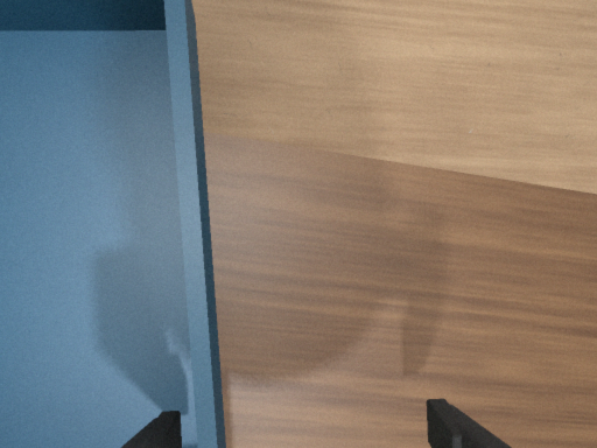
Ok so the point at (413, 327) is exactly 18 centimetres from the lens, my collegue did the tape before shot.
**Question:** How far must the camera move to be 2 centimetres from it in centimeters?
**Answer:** Going by the figure you gave, it's 16 centimetres.

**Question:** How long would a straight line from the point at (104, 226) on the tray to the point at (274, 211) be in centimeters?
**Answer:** 6.2 centimetres

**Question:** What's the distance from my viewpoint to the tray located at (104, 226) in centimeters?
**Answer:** 15.7 centimetres.

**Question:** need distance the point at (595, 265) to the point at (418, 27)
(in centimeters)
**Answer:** It comes to 12.9 centimetres.

